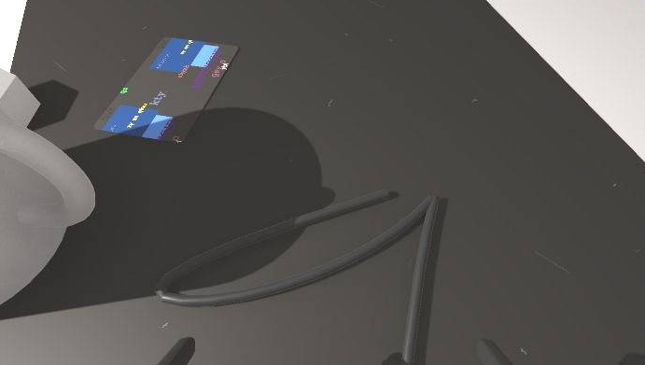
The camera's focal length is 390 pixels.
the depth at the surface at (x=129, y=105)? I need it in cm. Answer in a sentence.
The camera is 23.4 centimetres from the surface at (x=129, y=105).
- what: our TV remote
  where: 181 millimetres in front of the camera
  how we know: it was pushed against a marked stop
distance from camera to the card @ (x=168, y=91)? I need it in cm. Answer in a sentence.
Its depth is about 24 centimetres.
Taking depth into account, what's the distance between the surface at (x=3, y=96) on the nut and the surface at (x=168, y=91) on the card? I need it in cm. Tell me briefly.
Just about 7.9 centimetres.
